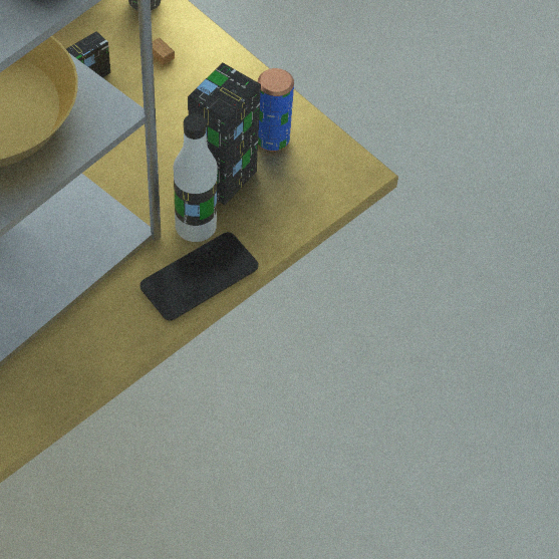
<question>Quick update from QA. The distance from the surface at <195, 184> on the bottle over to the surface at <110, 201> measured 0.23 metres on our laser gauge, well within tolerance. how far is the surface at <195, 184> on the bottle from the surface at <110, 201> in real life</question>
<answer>0.23 metres</answer>
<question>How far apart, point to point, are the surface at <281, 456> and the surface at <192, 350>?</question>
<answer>around 0.38 metres</answer>
